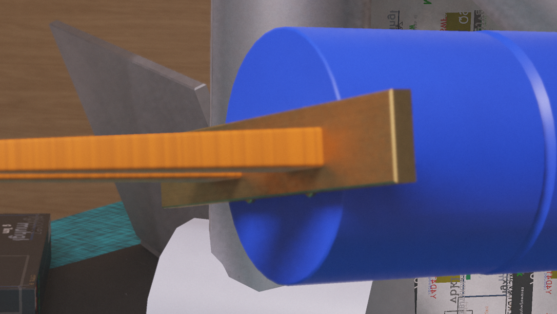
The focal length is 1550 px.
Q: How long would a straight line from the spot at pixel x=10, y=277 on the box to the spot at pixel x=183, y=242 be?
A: 38 centimeters
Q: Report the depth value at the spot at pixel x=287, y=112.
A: 39.7 centimeters
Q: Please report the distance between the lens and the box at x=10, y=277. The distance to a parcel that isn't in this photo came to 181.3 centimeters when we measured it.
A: 102.7 centimeters
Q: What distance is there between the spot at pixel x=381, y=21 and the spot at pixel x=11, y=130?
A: 367.6 centimeters
